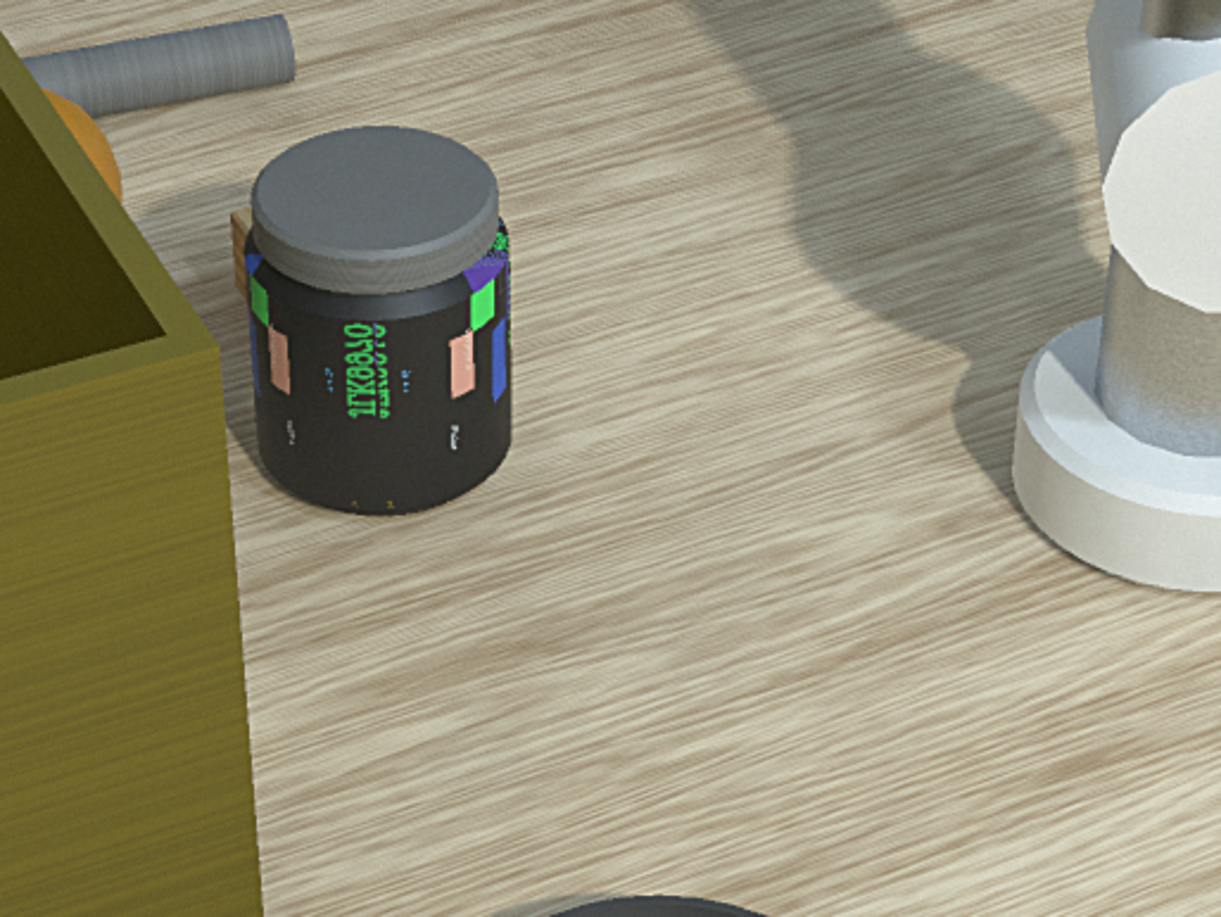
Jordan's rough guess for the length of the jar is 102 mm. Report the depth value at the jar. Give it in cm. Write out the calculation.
True size ≈ 11.3 cm
Opposite edges: (375, 126), (381, 513)
Size in the image = √((381 - 375)² + (513 - 126)²) = 387 px
Focal length ≈ 3190 px
Depth = focal length · true size / size in the image = 3190 · 11.3 / 387 = 93.1 cm
